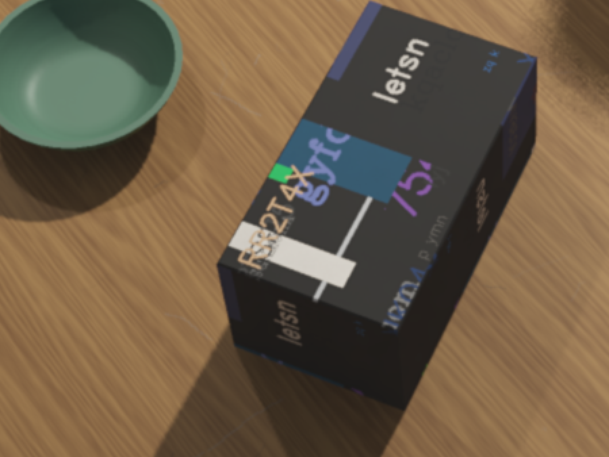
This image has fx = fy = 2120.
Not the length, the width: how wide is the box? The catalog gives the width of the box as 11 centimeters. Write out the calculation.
Actual size ≈ 11.0 cm (from the question)
There's nothing to calculate: the width is 11.0 cm.
